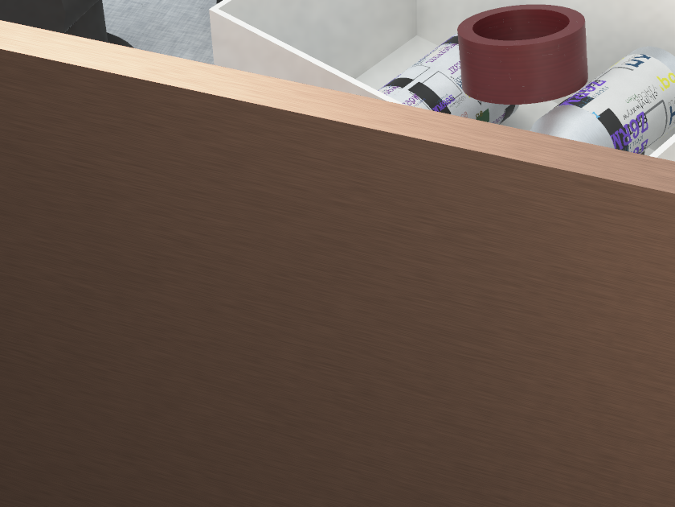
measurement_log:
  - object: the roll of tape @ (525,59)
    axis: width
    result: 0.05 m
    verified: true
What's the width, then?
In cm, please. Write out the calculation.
True size = 5.0 cm (given)
Answer: 5.0 cm
